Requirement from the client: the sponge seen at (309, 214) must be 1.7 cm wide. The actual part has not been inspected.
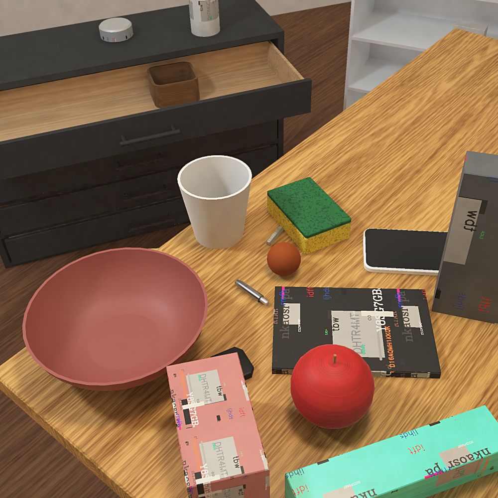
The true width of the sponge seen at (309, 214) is 7.3 cm.
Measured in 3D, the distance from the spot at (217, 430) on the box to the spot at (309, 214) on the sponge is 34.3 cm.
